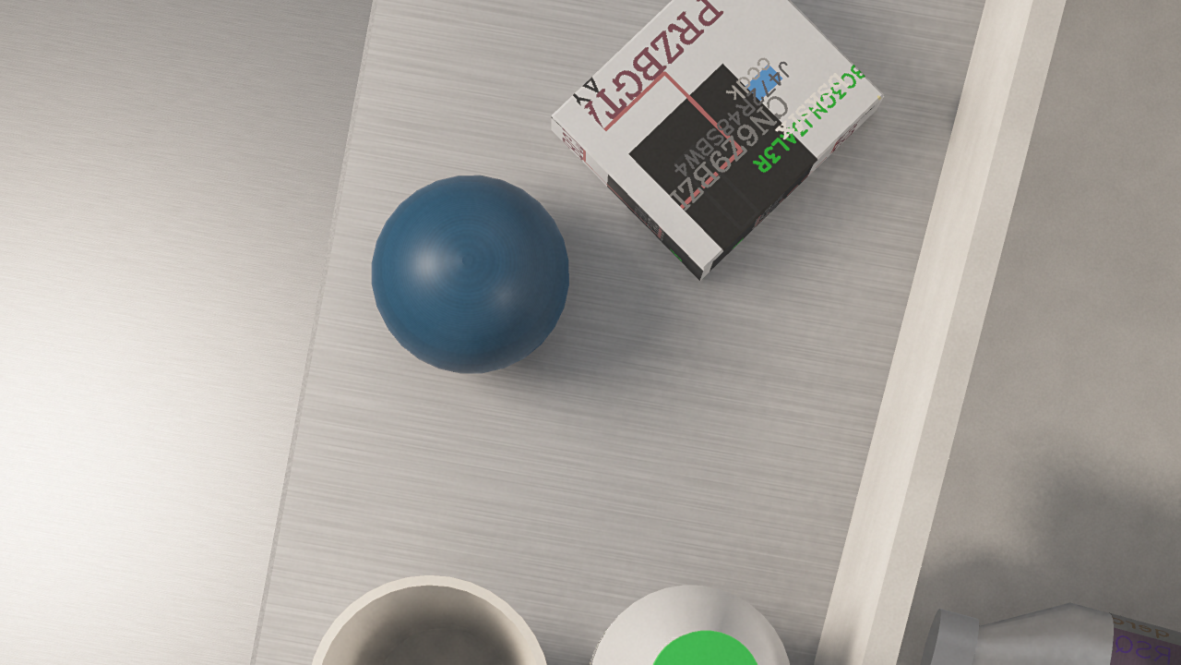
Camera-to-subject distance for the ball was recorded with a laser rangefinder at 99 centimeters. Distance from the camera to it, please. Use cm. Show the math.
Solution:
Distance from the camera ≈ 99.0 cm (given)
No estimate is needed, so the answer is 99.0 cm.
